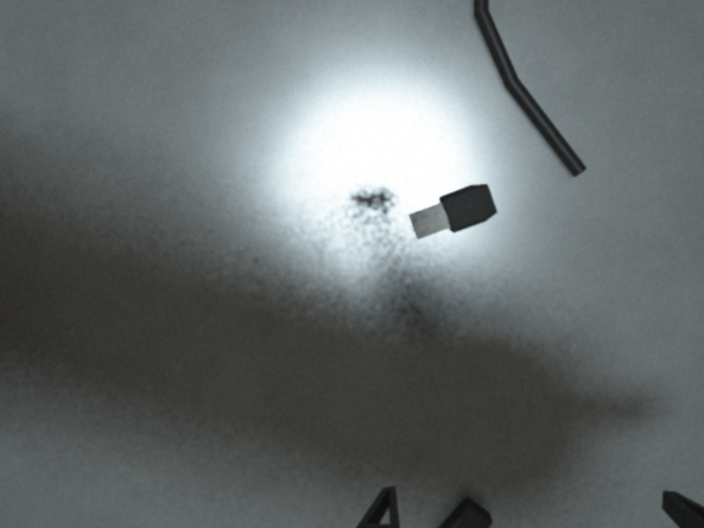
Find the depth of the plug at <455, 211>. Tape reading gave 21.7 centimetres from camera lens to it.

21.7 centimetres

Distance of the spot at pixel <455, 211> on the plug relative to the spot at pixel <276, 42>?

About 9.7 centimetres

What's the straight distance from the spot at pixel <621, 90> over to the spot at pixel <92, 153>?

About 21.3 centimetres

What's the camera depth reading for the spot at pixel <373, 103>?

About 22.4 centimetres

